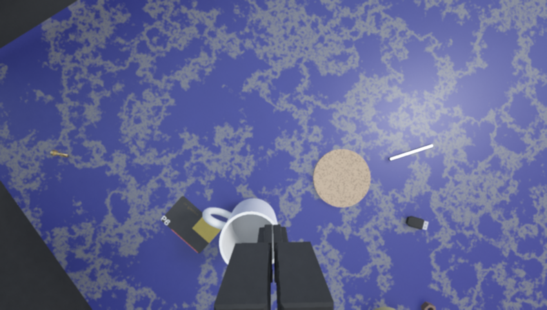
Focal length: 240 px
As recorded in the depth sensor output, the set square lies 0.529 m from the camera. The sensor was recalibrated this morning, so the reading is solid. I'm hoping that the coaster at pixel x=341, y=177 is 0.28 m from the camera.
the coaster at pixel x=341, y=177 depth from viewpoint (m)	0.411
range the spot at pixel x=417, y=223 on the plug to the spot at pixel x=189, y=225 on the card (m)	0.384
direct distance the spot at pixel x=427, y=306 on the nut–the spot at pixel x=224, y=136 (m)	0.447
